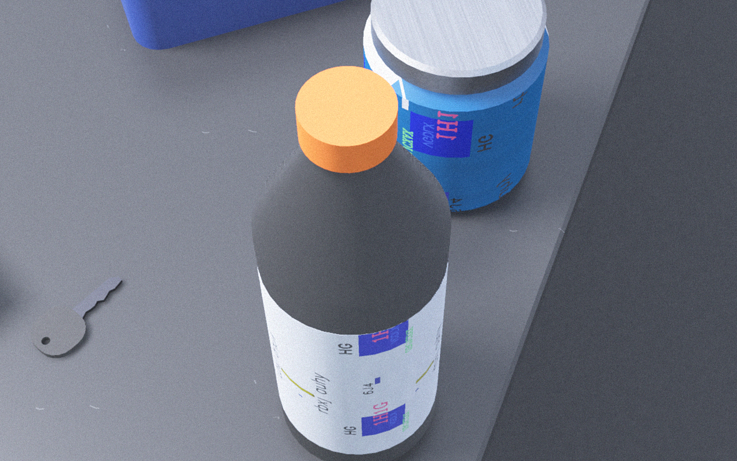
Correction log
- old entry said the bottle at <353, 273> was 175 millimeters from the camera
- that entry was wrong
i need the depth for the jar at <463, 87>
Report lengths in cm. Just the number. 47.8
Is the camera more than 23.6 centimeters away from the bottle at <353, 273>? Yes.
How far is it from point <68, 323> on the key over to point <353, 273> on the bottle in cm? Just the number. 20.5
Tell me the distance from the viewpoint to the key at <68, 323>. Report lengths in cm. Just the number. 52.1
